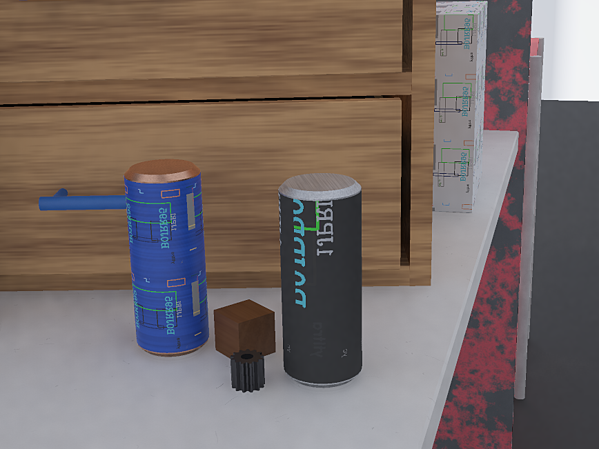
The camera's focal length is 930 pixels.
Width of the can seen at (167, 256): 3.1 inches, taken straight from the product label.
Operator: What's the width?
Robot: 3.1 inches wide.
